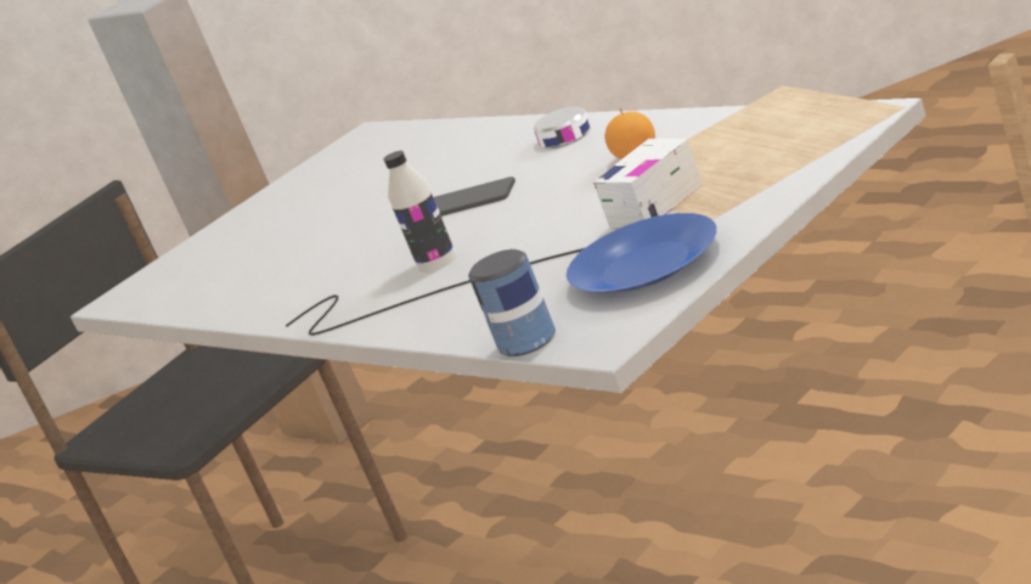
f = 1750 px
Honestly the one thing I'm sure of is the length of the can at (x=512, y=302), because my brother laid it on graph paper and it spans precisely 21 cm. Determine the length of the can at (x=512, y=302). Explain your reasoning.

Real span ≈ 21.0 cm (your figure)
Answer: 21.0 cm
